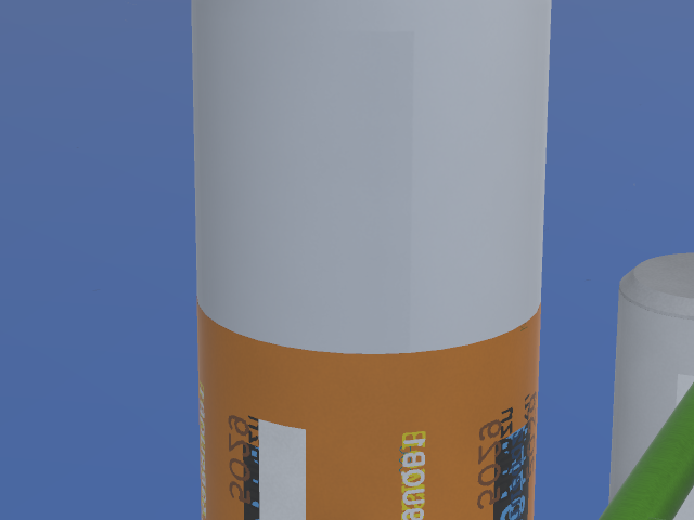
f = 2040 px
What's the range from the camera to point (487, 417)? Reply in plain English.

The camera sees point (487, 417) at a depth of 19.6 inches.

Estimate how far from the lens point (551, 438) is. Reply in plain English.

Seen from the camera, point (551, 438) lies at a depth of 32.7 inches.

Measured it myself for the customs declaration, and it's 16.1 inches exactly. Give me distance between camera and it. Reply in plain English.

Seen from the camera, point (551, 438) lies at a depth of 16.1 inches.

